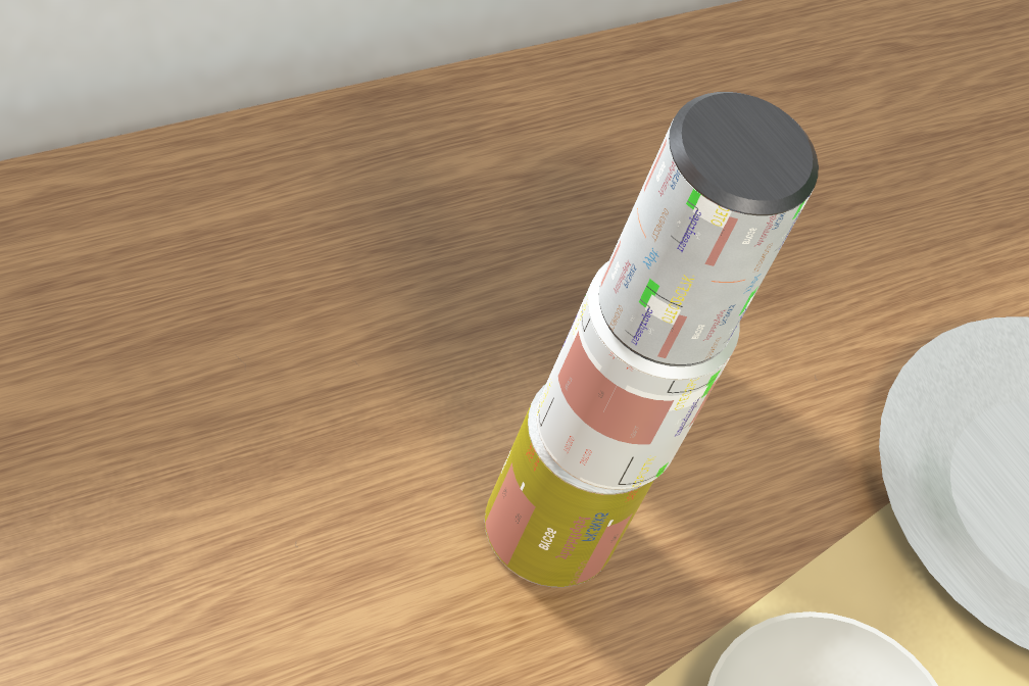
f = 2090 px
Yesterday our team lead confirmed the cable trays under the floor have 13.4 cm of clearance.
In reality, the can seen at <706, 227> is 6.4 cm wide.
